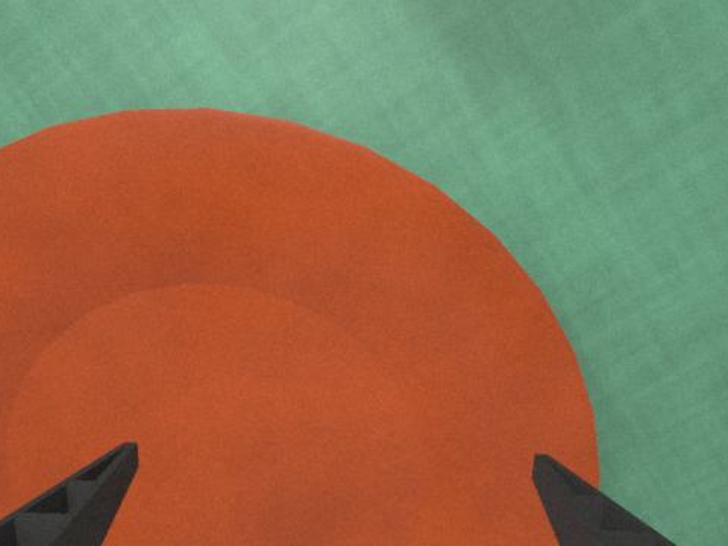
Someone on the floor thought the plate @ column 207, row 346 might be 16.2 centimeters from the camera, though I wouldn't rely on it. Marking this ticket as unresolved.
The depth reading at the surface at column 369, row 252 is 16.7 centimeters.
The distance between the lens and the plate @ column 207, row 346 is 18.2 centimeters.
